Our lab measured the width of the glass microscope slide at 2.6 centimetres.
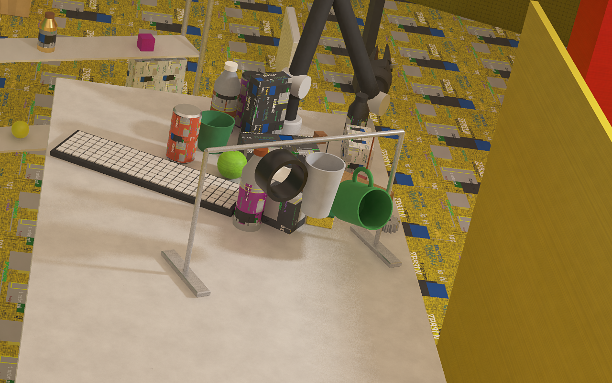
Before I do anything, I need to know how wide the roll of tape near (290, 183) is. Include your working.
Depth ≈ 298.2 cm
Endpoints: (263, 157), (299, 193)
Apparent size = √((299 - 263)² + (193 - 157)²) = 51 px
Focal length ≈ 1530 px
Real size = depth · apparent size / focal length = 298.2 · 51 / 1530 = 9.9 cm
